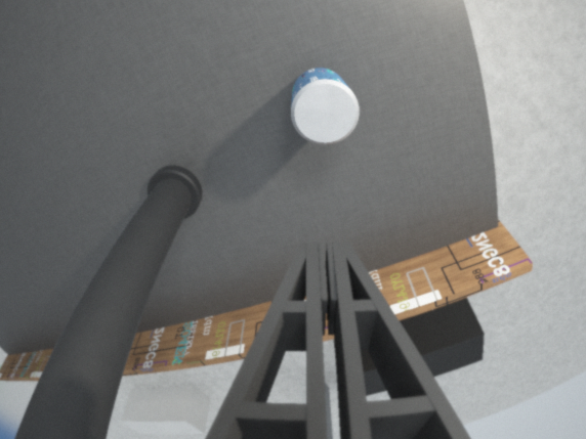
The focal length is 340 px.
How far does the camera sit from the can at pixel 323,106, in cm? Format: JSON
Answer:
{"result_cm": 33.9}
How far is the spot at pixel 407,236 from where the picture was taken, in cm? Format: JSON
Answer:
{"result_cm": 56.4}
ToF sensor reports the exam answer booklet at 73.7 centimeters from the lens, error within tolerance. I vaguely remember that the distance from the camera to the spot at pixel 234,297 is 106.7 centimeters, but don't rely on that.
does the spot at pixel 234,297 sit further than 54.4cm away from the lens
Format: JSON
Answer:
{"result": true}
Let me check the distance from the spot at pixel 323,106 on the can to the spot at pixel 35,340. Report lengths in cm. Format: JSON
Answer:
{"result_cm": 110.1}
